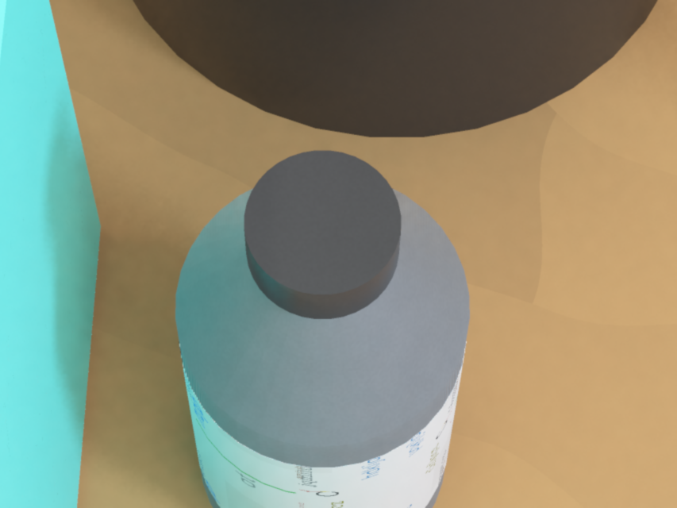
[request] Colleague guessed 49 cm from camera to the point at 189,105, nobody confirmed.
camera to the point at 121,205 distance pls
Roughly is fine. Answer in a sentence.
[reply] The depth at the point at 121,205 is 59 cm.
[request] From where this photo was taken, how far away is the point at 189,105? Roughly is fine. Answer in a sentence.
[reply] The camera sees the point at 189,105 at a depth of 61 cm.
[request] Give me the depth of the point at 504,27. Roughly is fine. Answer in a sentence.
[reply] The depth at the point at 504,27 is 55 cm.
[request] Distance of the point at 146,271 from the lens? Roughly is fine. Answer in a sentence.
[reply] The depth at the point at 146,271 is 59 cm.
